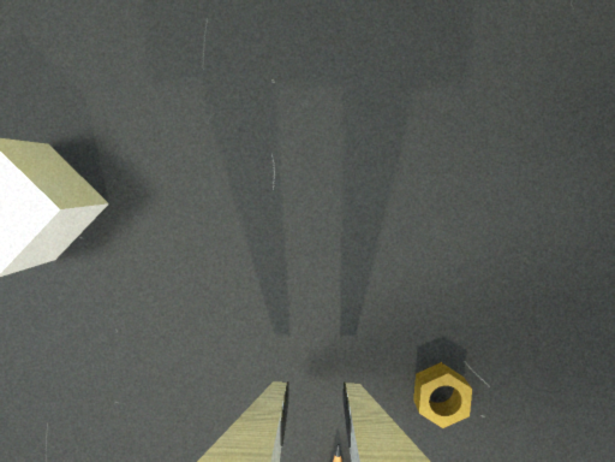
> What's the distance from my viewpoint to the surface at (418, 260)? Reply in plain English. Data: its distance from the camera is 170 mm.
The depth is 170 mm.
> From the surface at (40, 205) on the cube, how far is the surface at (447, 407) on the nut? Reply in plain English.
I get 165 mm.
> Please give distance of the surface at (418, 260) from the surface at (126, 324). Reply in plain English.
Straight line: 121 mm.
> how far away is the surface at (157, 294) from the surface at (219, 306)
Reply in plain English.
It comes to 25 mm.
